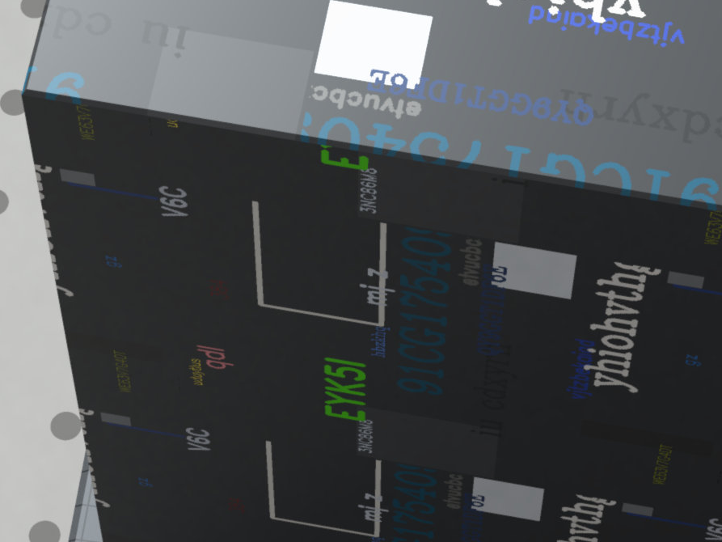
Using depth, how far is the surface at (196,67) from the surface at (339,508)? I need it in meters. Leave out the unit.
0.16
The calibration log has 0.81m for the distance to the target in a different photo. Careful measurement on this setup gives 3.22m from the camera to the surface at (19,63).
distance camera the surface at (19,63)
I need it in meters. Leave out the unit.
3.22
